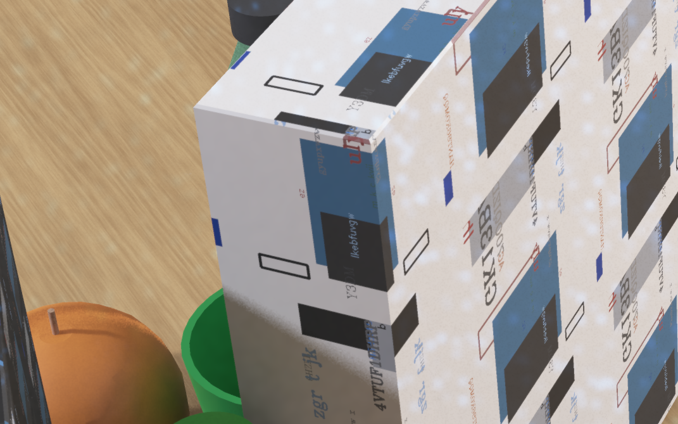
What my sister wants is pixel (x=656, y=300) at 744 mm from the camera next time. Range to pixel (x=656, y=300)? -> 849 mm.
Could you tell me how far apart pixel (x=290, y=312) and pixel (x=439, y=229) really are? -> 47 mm.
